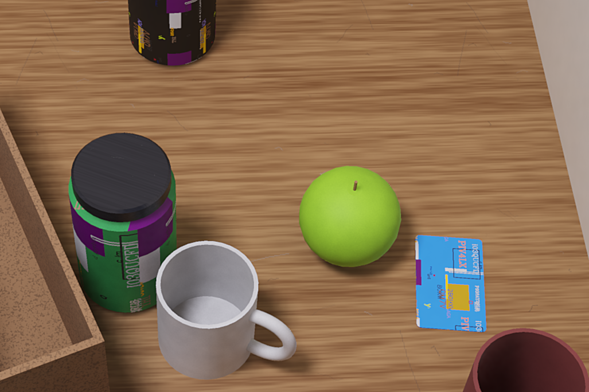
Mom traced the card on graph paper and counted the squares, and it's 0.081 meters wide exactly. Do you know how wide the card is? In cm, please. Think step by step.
Physical size ~ 8.1 cm (given)
No estimate is needed, so the answer is 8.1 cm.
